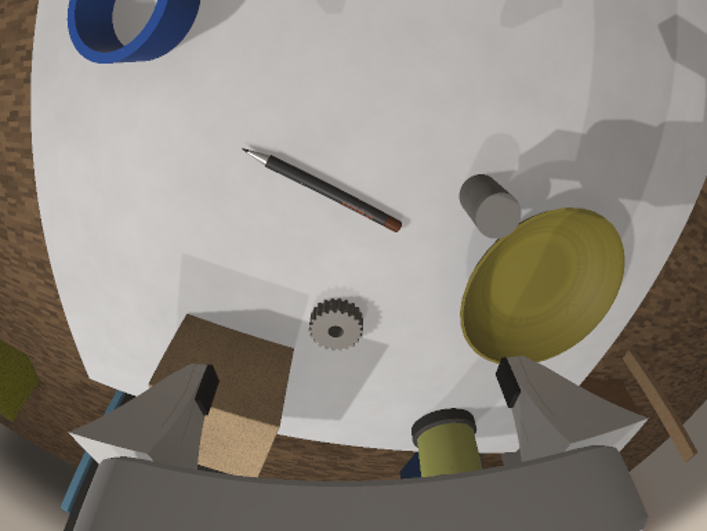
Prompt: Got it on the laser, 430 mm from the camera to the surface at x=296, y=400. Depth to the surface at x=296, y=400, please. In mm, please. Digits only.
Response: 430

